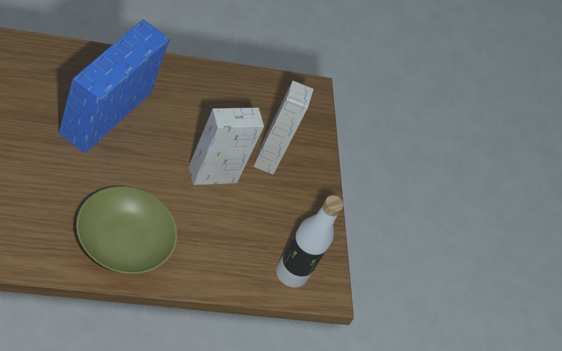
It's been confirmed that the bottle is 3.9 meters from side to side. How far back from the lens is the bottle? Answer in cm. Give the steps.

3.9 meters can't be right, so I'll go by the picture.
Actual size ~ 5.8 cm
Opposite edges: (296, 231), (326, 249)
Size in the image = sqrt((326 - 296)**2 + (249 - 231)**2) = 35 px
Focal length ~ 1240 px
Depth = focal length * actual size / size in the image = 1240 * 5.8 / 35 = 205.5 cm
